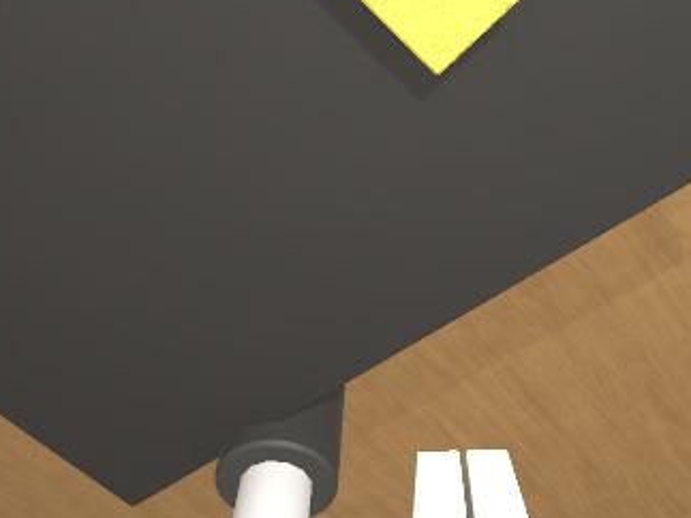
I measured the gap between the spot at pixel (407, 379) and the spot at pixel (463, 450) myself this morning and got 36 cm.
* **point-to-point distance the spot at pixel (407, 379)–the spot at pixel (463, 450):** 36 cm
